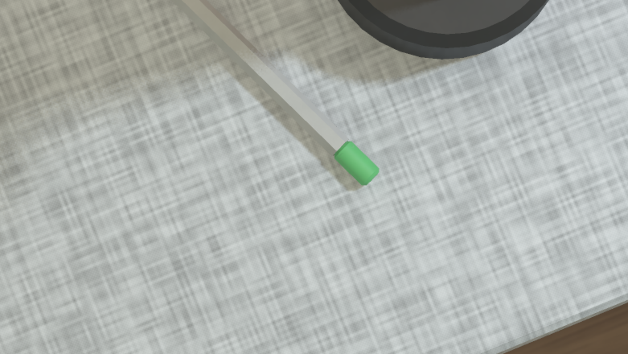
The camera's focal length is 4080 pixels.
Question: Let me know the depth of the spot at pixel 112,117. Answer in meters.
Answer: 1.34 meters

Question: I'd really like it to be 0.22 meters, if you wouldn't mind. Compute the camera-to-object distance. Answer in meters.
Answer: 1.34 meters

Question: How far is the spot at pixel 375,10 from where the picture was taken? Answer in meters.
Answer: 1.31 meters

